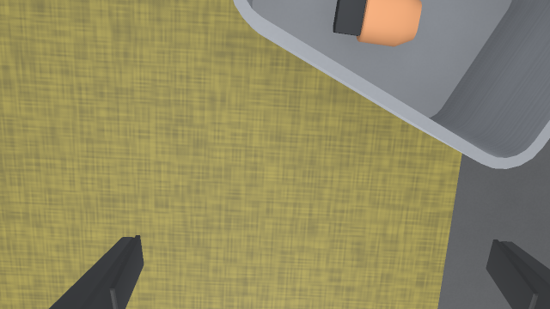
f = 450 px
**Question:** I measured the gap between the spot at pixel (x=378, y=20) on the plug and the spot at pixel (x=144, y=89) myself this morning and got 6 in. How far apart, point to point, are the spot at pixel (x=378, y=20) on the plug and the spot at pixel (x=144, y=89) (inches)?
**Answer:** 6 in

